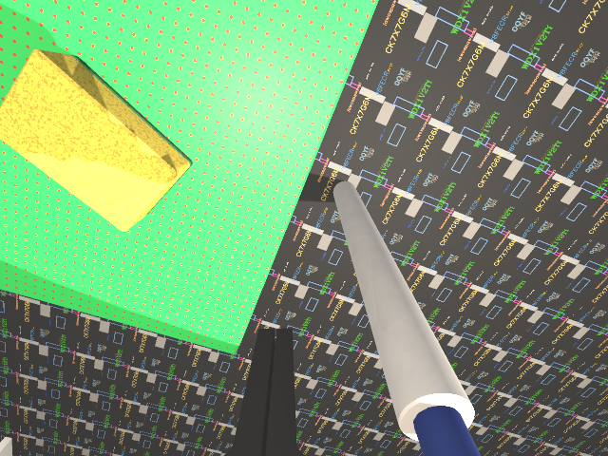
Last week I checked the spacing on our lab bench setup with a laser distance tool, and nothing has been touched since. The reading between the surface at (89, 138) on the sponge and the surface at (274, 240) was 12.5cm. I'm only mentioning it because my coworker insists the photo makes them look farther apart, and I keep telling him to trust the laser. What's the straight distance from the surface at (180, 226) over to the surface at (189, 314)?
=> I get 8.1cm.
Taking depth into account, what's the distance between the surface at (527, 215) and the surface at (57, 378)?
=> Straight line: 193.4cm.
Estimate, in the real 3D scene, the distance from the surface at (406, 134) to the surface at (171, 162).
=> It comes to 81.6cm.
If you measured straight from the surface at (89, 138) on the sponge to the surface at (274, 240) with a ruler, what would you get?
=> Straight line: 12.5cm.
